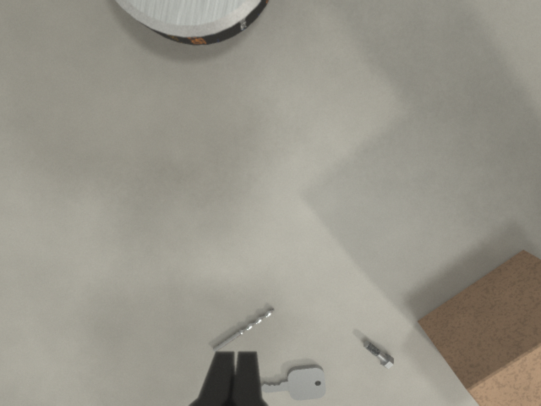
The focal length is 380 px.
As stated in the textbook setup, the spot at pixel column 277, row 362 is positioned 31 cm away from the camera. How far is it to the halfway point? 15.5 cm.
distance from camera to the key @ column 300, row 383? 31.1 cm.
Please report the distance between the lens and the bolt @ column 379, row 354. 30.2 cm.
